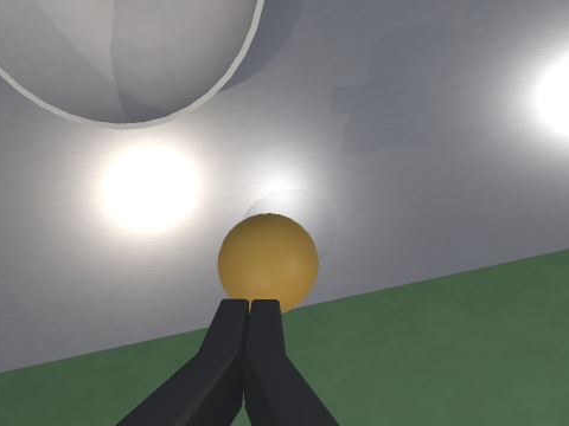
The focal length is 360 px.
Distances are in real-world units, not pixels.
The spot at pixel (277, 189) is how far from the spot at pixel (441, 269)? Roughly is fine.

14 cm

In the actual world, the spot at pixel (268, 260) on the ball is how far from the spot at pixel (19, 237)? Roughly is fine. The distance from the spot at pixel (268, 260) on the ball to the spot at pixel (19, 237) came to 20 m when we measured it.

Roughly 20 cm. The 20 m figure must have the wrong number or unit.

